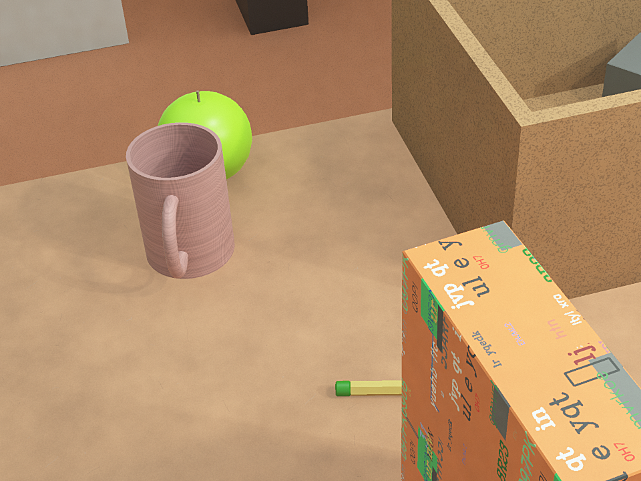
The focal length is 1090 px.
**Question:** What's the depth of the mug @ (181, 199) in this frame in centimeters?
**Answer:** 79.8

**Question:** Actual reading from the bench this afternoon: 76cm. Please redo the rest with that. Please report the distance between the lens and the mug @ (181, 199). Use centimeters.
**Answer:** 76

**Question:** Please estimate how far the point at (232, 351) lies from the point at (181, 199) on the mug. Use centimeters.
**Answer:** 11.1

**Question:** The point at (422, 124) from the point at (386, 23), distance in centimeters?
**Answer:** 187.8

